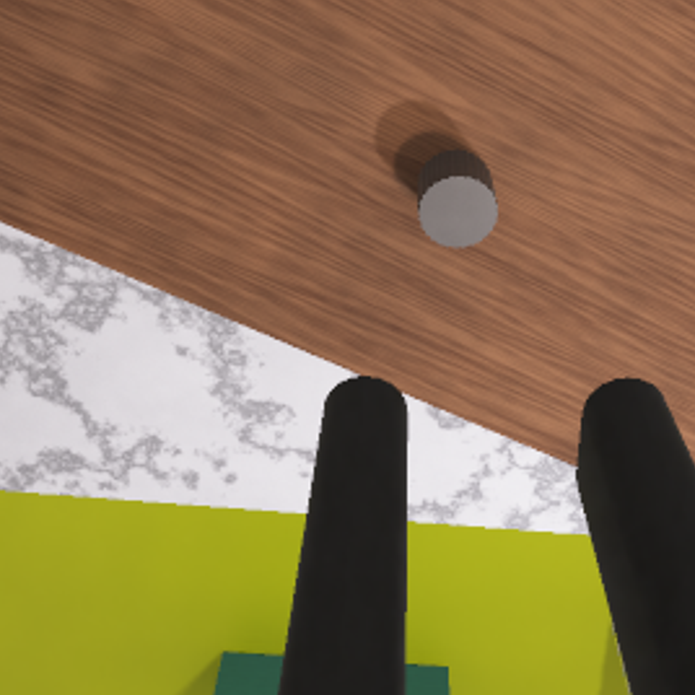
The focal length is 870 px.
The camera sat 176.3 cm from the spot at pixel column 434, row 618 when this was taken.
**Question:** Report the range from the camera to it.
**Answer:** 176.3 cm.

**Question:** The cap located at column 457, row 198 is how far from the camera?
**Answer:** Approximately 37.7 cm.

